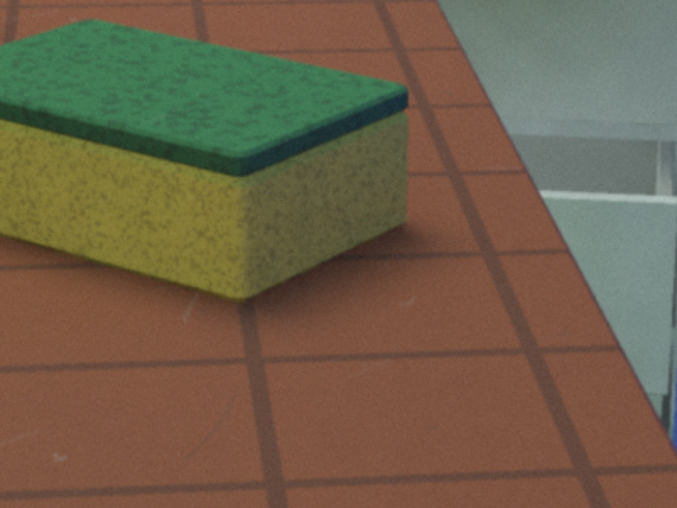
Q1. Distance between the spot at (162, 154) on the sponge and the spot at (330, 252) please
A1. 49 millimetres

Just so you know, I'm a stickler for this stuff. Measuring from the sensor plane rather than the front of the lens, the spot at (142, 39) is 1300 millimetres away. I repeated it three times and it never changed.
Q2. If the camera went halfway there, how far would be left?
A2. 650 millimetres

